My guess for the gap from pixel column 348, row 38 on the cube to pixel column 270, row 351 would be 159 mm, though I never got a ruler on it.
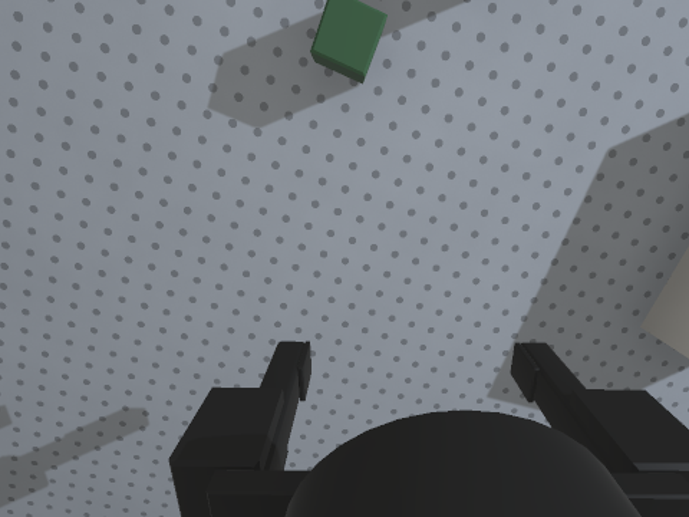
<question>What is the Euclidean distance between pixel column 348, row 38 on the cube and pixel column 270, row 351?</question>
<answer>Estimated: 187 mm.</answer>
